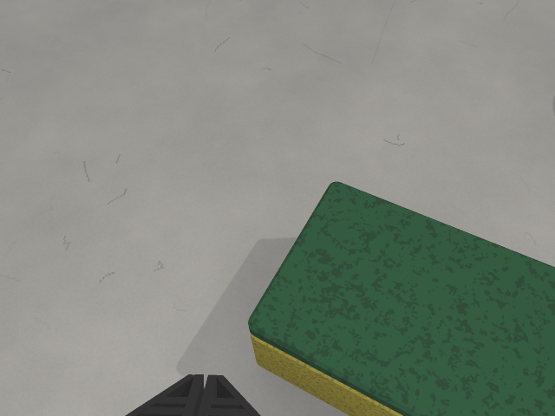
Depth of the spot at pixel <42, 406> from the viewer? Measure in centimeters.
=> Approximately 15.1cm.
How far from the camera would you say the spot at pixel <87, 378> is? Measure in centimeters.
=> Approximately 15.6cm.
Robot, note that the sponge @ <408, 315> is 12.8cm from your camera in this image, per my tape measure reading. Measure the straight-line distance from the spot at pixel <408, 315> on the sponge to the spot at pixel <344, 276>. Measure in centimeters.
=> Approximately 2cm.
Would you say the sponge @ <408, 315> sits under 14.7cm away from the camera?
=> Yep.
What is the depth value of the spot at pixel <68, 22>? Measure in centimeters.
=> Approximately 27.5cm.
